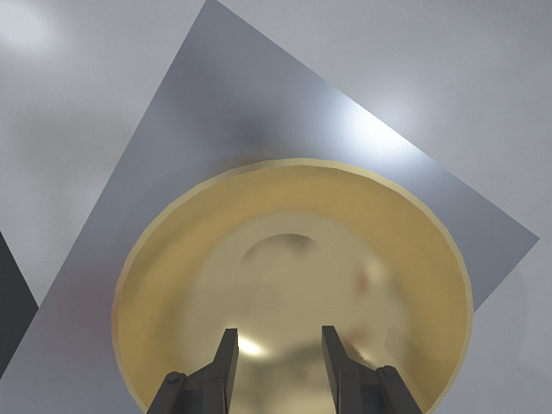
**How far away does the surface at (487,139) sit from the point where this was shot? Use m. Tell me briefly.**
I'd say 0.188 m.

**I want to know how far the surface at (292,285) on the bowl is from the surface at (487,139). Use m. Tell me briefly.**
~0.154 m

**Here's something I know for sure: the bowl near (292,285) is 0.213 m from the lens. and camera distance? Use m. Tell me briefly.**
The answer is 0.213 m.

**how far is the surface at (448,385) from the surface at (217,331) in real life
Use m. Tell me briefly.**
I get 0.143 m.

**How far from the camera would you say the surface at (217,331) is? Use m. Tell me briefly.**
0.211 m.

